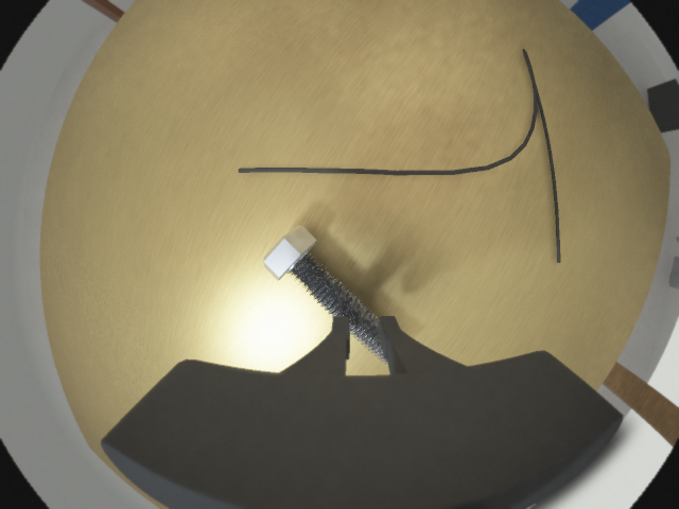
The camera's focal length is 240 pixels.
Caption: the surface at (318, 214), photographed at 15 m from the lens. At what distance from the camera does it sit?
It looks closer to 15.4 cm, so I'd double-check that 15 m.
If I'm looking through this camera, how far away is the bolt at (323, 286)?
13.8 cm
